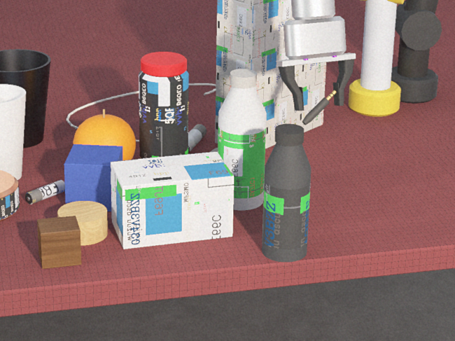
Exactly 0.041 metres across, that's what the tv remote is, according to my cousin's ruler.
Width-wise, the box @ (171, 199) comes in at 0.13 metres.
